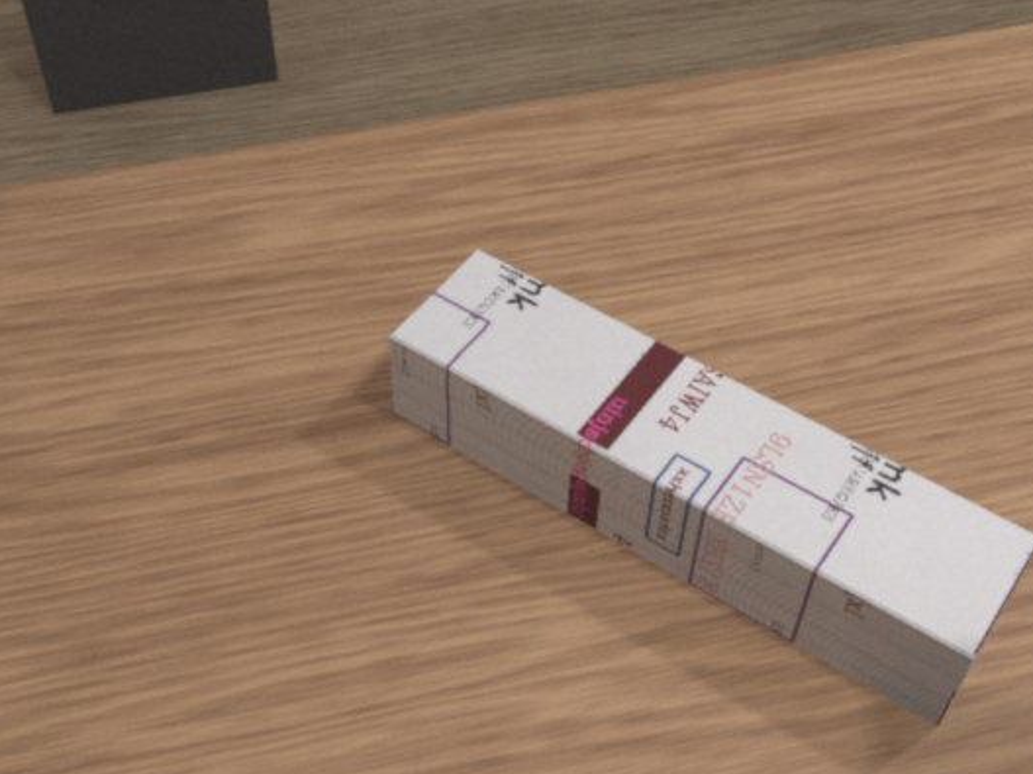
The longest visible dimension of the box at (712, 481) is 193 mm.
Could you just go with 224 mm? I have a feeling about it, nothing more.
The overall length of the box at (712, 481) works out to 193 mm.
